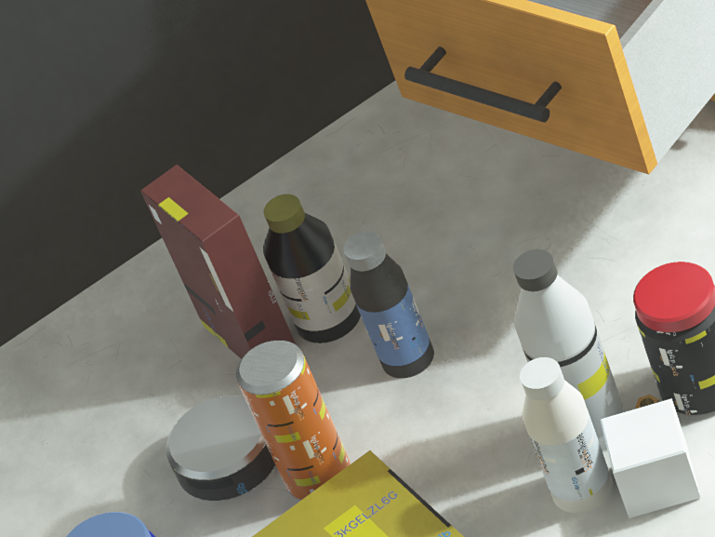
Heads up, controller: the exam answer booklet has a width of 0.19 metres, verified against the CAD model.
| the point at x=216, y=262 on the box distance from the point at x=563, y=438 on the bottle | 0.33 metres |
